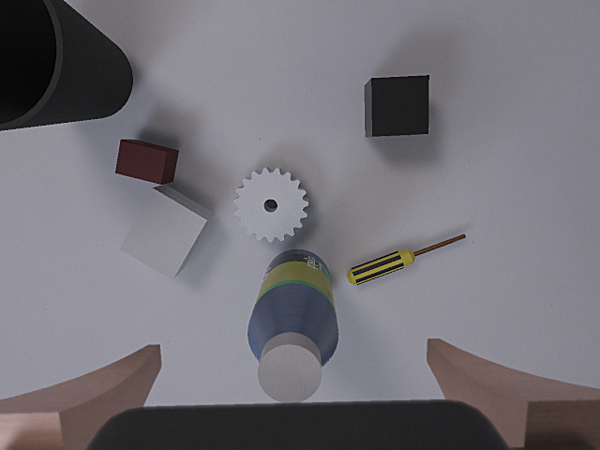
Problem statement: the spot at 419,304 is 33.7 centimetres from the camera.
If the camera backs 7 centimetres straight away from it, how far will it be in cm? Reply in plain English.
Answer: That comes to 40.7 centimetres.
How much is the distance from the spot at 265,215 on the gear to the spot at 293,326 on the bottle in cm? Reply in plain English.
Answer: It comes to 11.1 centimetres.
